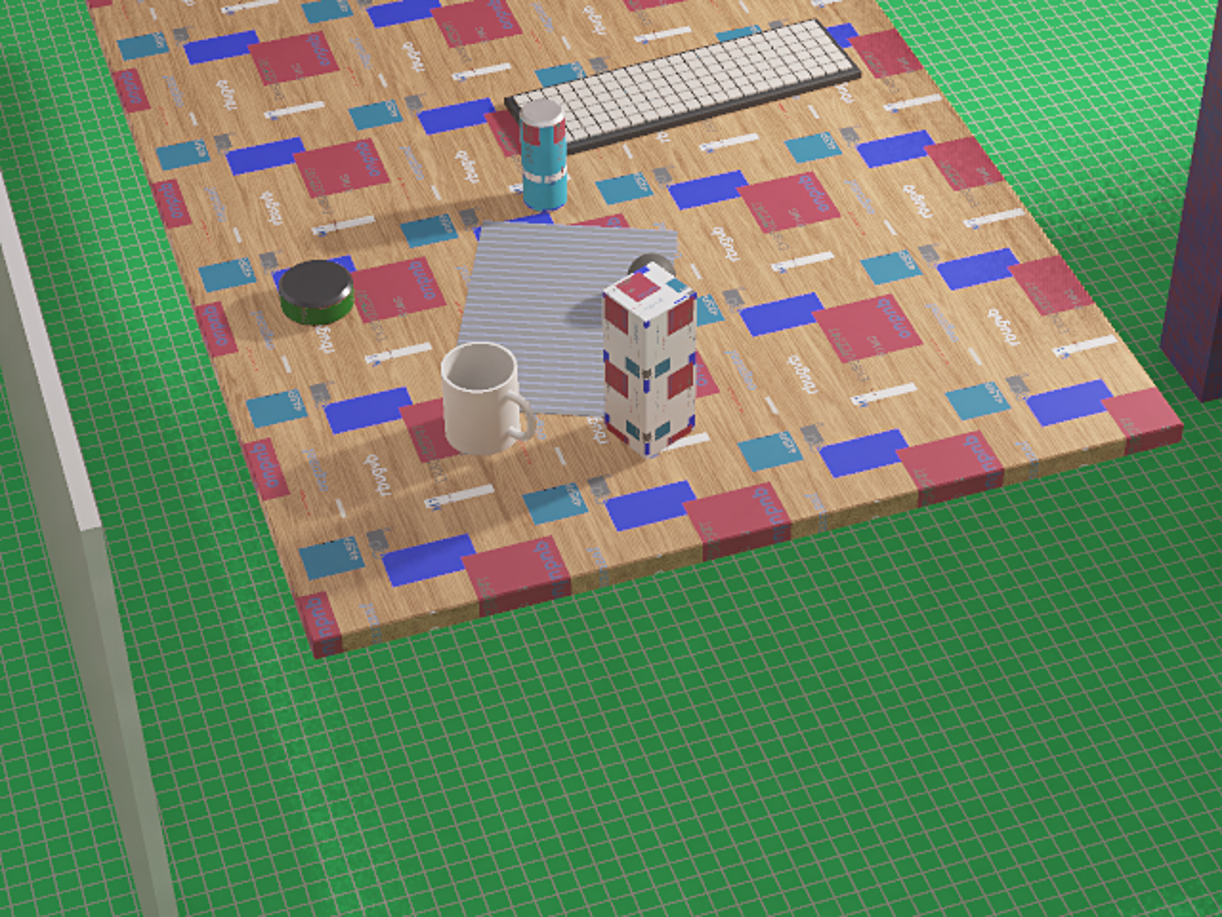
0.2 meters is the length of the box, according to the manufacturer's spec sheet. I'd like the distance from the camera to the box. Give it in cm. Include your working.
Physical size ≈ 20.0 cm (given)
Opposite edges: (649, 264), (649, 455)
Size in the image = 455 − 264 = 191 px
Focal length ≈ 2720 px
Depth = focal length × physical size / size in the image = 2720 × 20.0 / 191 = 284.8 cm
